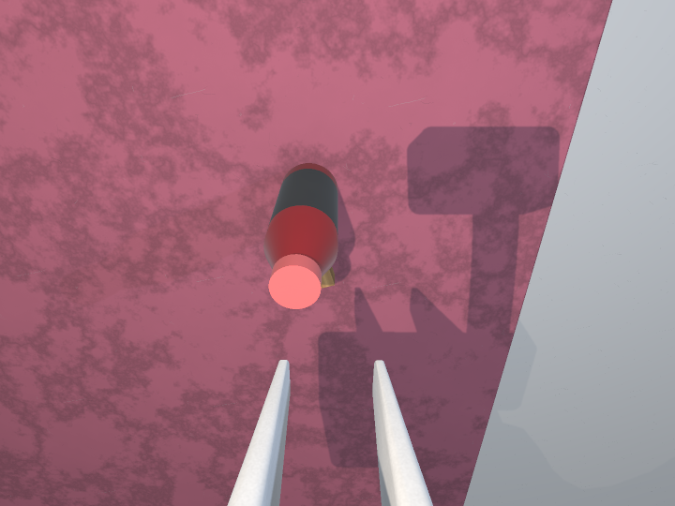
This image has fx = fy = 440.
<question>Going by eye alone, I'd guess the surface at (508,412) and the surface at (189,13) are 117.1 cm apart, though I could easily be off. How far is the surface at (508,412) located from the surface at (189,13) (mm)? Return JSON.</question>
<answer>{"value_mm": 1629}</answer>
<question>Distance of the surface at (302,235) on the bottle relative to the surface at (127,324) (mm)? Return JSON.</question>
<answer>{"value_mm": 286}</answer>
